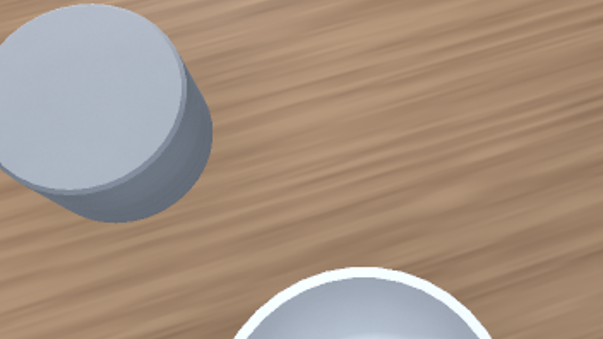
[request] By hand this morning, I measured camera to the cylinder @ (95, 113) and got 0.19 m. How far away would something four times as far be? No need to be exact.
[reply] 0.76 m
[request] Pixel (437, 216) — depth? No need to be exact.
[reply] 0.21 m
